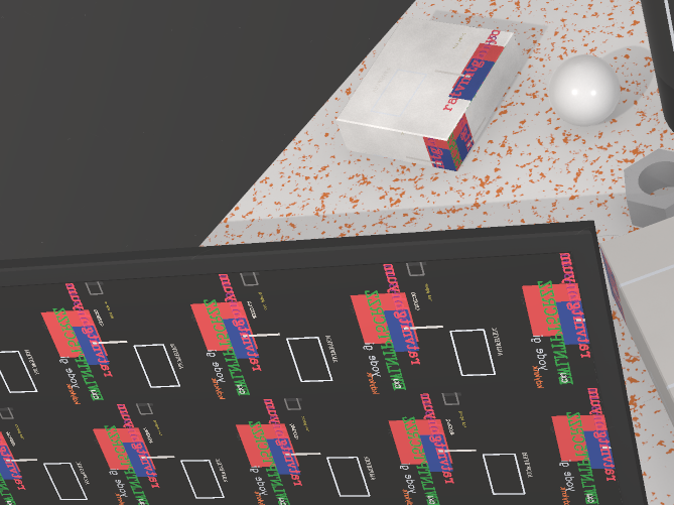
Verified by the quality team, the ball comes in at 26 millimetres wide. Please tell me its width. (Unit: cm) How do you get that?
True size: about 2.6 cm (given)
No estimate is needed, so the answer is 2.6 cm.
